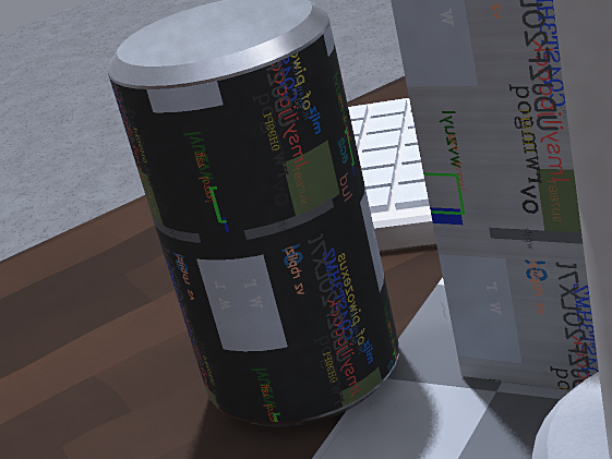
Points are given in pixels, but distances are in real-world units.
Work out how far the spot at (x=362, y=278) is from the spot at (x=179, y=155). 70 mm
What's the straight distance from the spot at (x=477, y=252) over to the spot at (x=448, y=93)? 50 mm
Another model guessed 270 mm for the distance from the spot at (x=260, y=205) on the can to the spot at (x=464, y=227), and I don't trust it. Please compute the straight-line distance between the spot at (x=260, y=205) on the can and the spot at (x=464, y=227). 61 mm
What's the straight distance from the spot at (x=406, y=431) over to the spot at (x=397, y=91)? 295 mm
